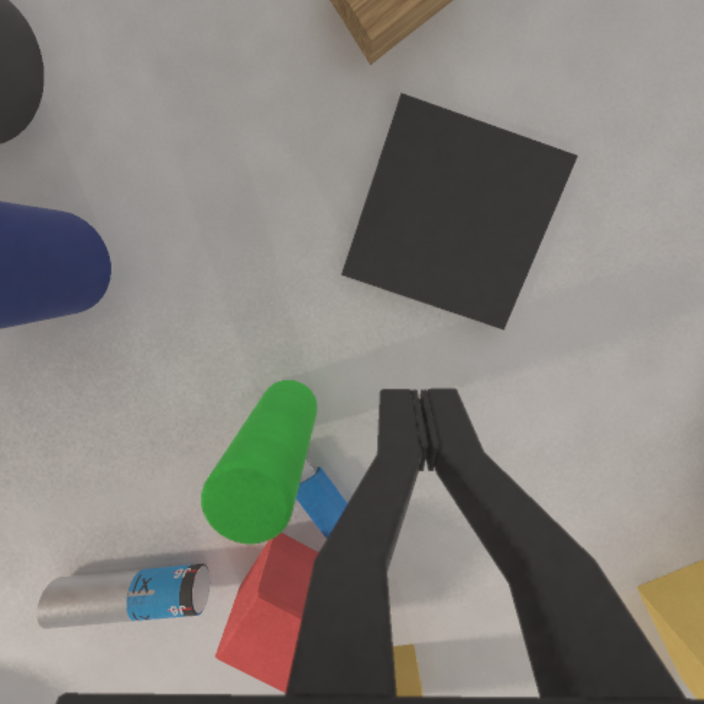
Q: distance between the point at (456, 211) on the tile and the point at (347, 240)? 3.9 cm
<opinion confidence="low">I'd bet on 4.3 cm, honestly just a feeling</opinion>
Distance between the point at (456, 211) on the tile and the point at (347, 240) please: 3.9 cm
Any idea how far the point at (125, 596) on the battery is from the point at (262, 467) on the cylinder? 12 cm
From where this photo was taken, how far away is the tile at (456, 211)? 13.5 cm
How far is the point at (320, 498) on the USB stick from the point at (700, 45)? 20.4 cm
